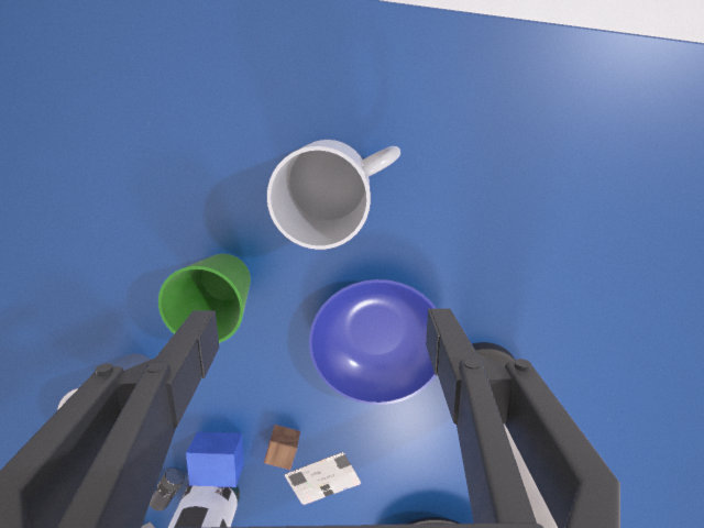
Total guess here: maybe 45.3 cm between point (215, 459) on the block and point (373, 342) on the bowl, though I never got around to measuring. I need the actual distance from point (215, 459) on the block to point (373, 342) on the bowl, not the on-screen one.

Approximately 23.5 cm.

